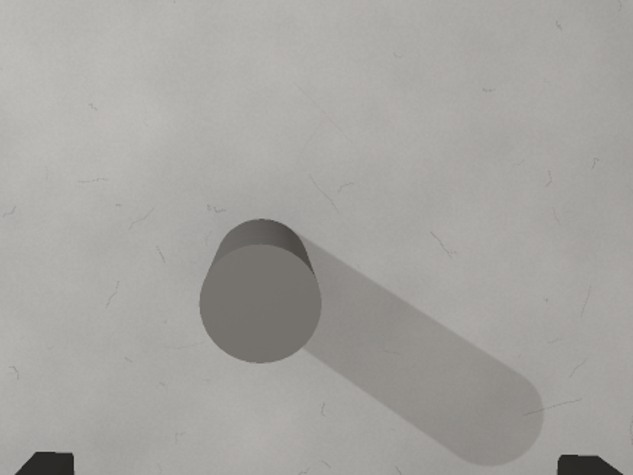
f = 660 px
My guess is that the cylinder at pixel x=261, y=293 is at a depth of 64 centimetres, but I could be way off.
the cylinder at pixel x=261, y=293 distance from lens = 14 centimetres.
